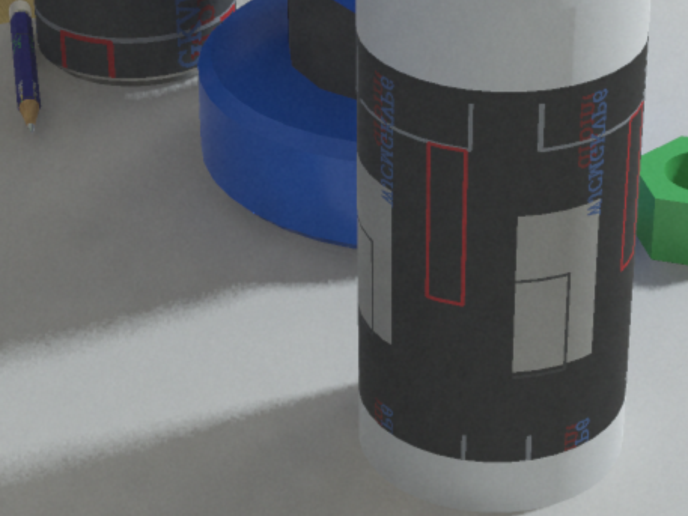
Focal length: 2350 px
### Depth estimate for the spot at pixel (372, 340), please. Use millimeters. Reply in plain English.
564 millimetres.

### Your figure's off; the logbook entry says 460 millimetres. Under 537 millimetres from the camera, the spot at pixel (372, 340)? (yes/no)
yes

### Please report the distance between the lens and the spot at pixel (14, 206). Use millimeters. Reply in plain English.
Depth: 567 millimetres.

